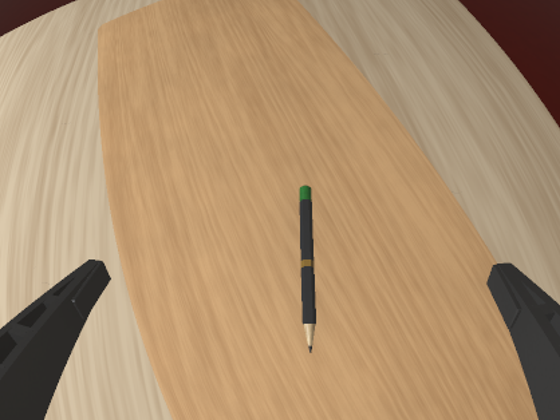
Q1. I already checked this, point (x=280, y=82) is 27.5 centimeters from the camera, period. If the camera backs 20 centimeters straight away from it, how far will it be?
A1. 47.5 centimeters

